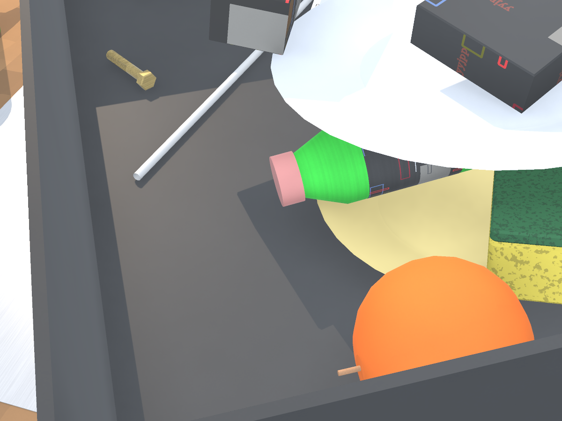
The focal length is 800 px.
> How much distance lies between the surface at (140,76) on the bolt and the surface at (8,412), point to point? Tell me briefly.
approx 276 millimetres
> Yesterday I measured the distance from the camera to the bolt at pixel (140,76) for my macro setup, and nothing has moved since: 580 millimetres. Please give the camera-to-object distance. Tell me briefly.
580 millimetres from the camera.
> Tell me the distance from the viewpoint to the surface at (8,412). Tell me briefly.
Depth: 391 millimetres.
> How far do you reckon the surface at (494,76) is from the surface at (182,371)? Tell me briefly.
I get 224 millimetres.
